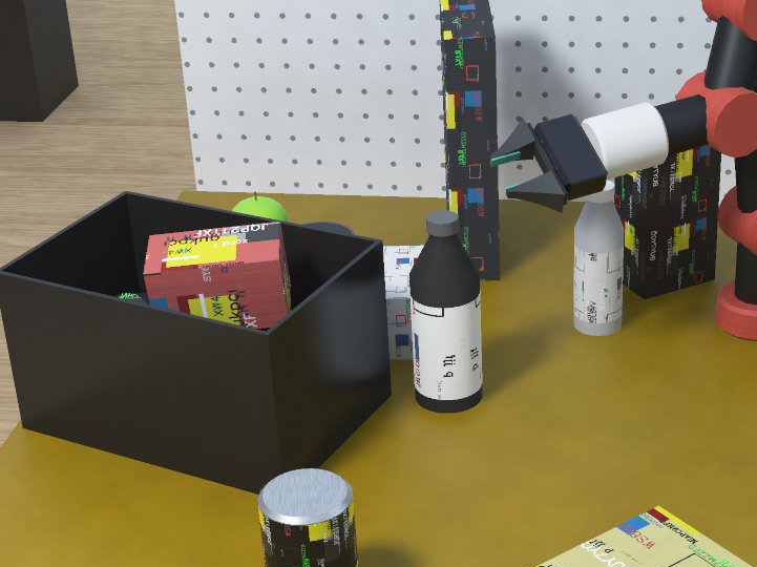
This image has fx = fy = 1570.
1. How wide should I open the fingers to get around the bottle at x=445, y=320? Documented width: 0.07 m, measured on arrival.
0.07 m
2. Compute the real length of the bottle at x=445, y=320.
~0.21 m
